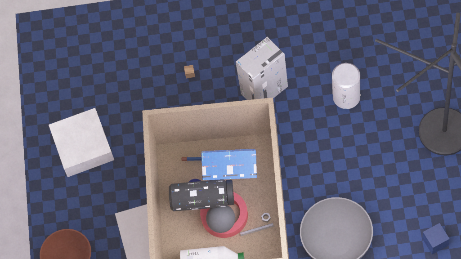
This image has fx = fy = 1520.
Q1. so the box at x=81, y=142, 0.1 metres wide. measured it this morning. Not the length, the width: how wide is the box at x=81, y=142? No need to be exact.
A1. 0.1 metres.

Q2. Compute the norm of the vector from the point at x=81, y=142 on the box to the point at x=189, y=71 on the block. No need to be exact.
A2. 0.3 metres.

